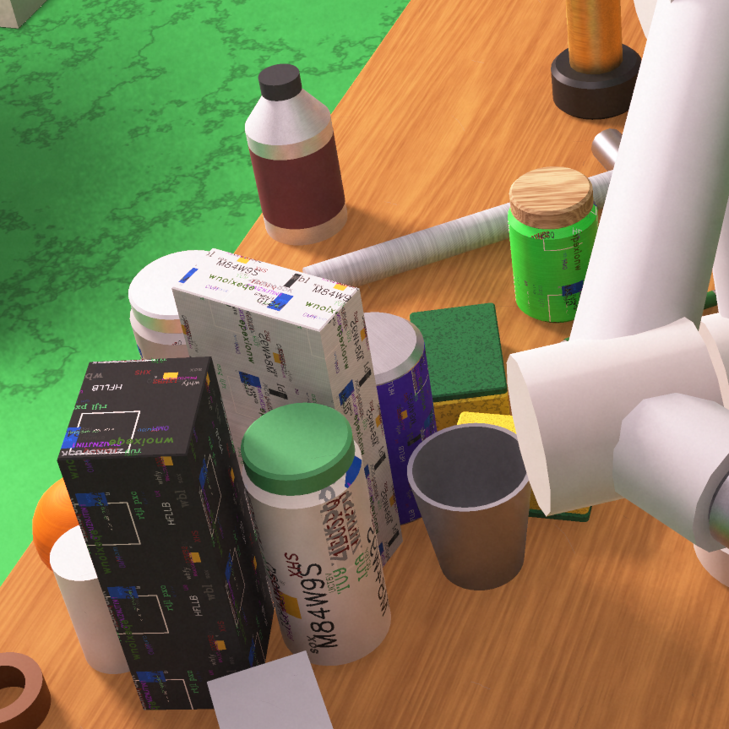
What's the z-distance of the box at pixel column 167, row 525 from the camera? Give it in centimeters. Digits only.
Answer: 83.7
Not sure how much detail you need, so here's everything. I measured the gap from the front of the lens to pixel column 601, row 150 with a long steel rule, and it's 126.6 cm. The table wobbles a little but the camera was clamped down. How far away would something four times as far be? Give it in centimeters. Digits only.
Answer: 506.4
